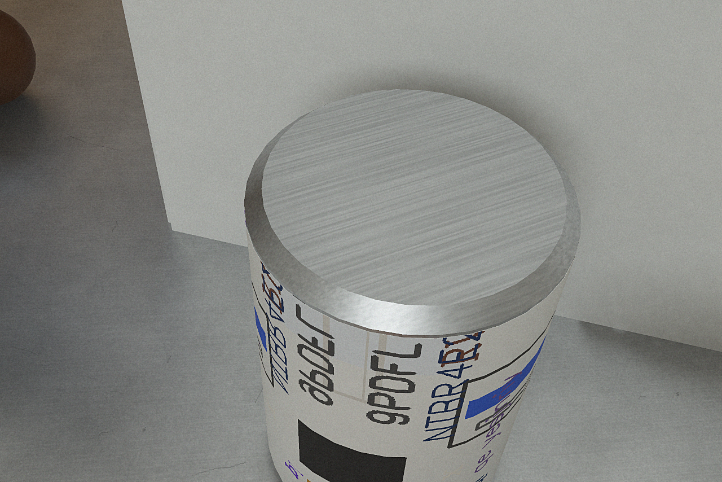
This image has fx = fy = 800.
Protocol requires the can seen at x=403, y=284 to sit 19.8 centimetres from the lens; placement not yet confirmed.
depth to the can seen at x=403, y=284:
15.5 centimetres
